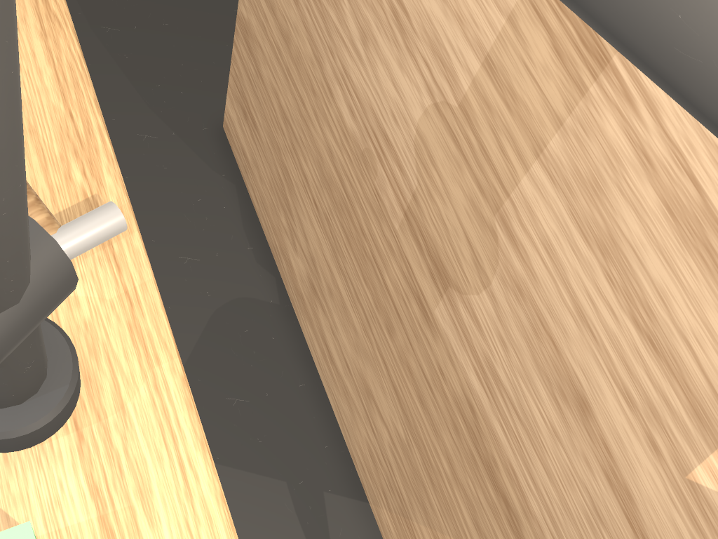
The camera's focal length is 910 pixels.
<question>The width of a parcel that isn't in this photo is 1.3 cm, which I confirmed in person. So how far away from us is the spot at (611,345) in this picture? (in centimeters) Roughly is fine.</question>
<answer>Approximately 70 cm</answer>
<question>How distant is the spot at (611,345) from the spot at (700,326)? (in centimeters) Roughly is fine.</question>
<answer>Approximately 10 cm</answer>
